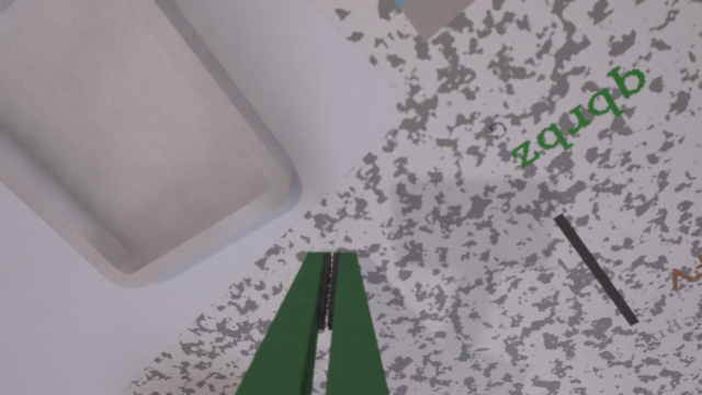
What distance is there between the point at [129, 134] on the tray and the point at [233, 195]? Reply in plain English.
The 3D distance between the point at [129, 134] on the tray and the point at [233, 195] comes to 43 mm.
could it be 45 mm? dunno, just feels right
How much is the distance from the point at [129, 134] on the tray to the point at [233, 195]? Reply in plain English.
Measured point to point, the point at [129, 134] on the tray and the point at [233, 195] are 43 mm apart.
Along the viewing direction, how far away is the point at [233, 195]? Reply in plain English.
Measured from the camera, the point at [233, 195] is 172 mm away.
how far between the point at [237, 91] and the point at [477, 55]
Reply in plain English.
Between the point at [237, 91] and the point at [477, 55], the distance is 84 mm.
